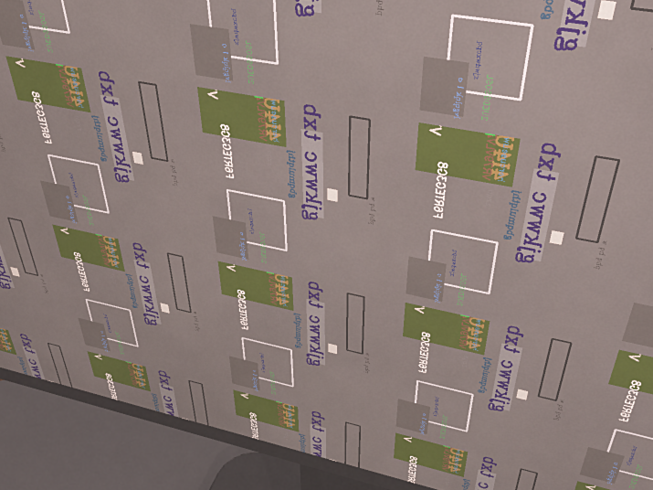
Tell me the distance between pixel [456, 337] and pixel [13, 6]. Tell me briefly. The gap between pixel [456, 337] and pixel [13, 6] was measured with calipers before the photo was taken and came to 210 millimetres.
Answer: It comes to 210 millimetres.
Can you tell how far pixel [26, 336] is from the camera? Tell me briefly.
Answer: The depth is 422 millimetres.
